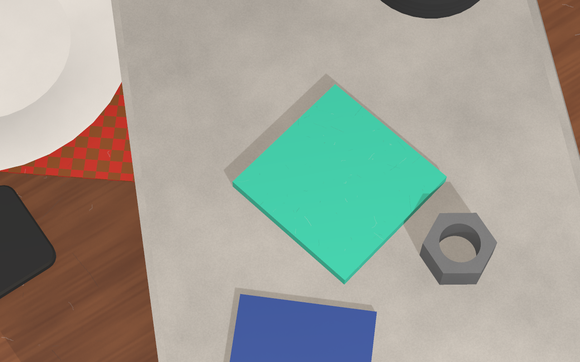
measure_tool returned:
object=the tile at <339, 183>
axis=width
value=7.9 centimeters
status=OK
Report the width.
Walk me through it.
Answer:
Actual size = 7.9 cm (your figure)
There's nothing to calculate: the width is 7.9 cm.
